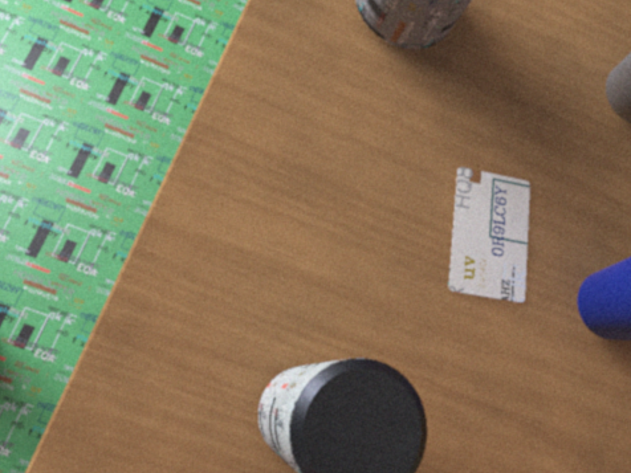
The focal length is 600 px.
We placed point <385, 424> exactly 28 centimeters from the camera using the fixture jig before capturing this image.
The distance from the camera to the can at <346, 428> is 27.6 centimeters.
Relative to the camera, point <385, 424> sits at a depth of 28 centimeters.
